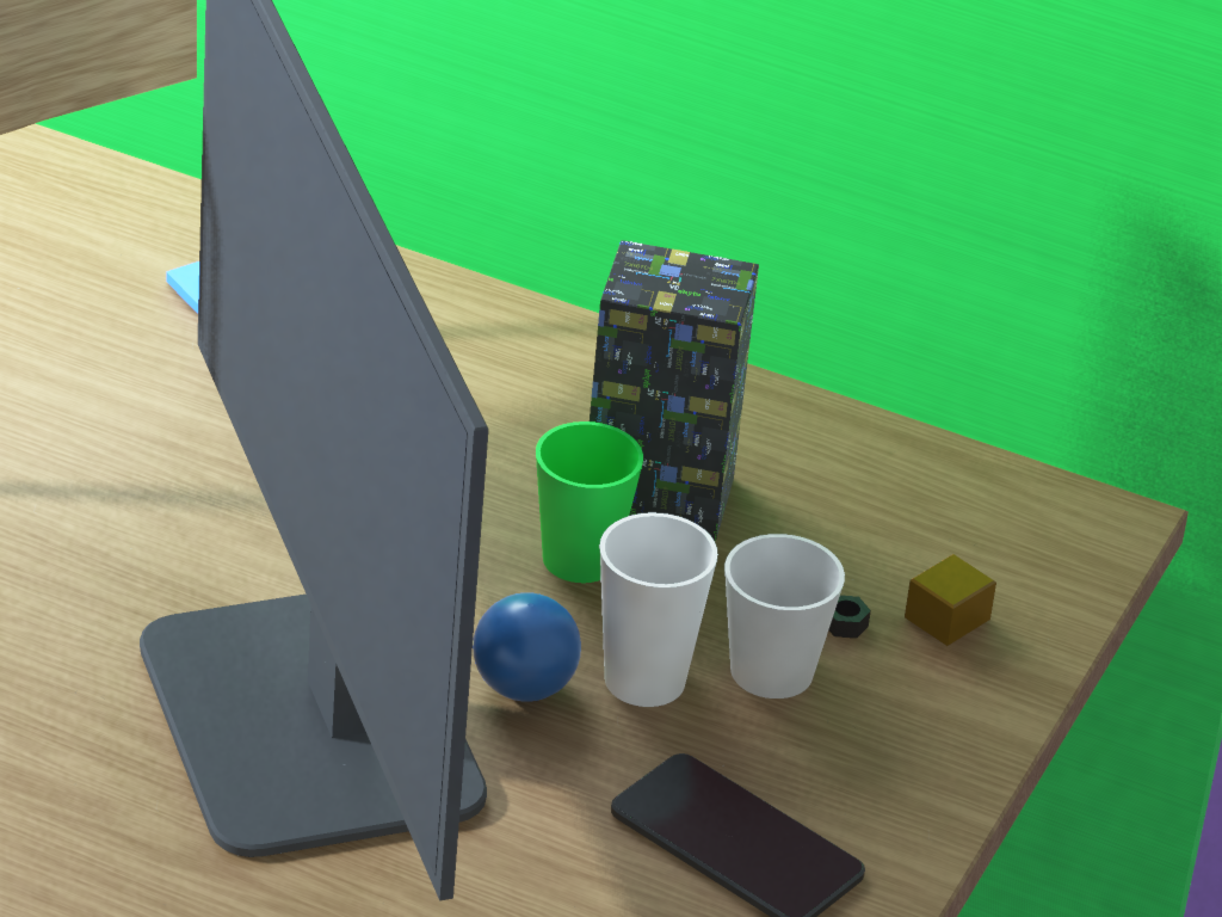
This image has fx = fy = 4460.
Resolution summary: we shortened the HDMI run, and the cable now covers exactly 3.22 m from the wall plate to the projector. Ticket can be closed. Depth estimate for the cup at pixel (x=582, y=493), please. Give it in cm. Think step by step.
True size: about 5.8 cm
Edge pixels: (539, 502), (631, 502)
Size in pixels = 631 - 539 = 92 px
Distance = focal length * true size / size in pixels = 4460 * 5.8 / 92 = 281.2 cm
